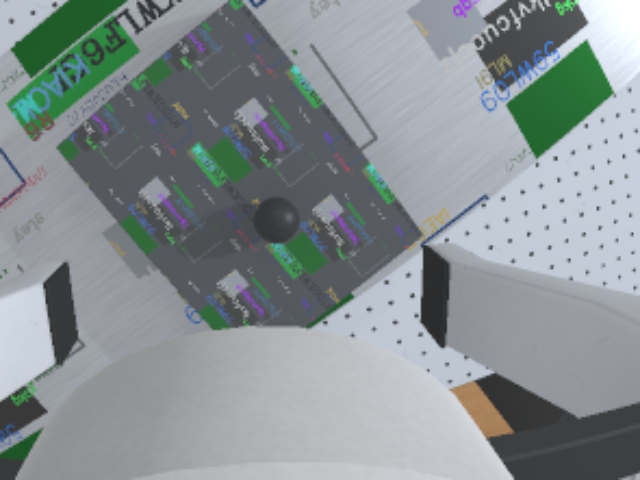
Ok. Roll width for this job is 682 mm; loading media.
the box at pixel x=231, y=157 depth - 308 mm
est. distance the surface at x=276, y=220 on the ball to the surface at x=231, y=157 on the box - 46 mm
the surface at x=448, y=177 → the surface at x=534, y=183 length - 69 mm
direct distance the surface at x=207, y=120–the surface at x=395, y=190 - 134 mm
